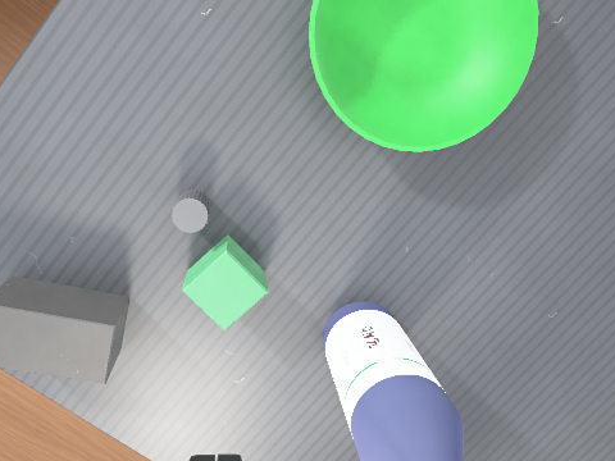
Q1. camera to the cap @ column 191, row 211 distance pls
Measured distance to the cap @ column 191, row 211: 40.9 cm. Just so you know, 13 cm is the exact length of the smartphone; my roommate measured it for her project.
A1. The camera sees the cap @ column 191, row 211 at a depth of 40.9 cm.

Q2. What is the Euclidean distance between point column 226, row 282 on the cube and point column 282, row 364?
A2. Measured point to point, point column 226, row 282 on the cube and point column 282, row 364 are 12.3 cm apart.

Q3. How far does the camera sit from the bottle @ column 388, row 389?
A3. Measured from the camera, the bottle @ column 388, row 389 is 35.2 cm away.

